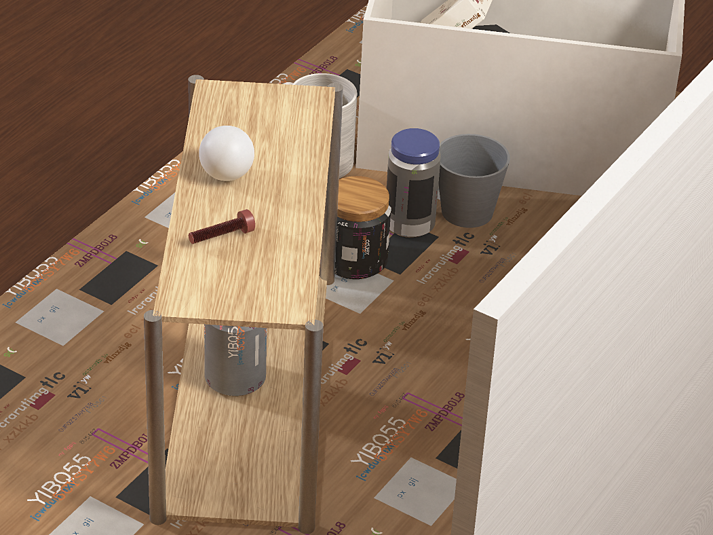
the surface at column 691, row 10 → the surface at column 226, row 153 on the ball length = 237 centimeters
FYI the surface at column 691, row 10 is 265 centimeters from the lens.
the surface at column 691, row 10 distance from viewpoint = 265 centimeters
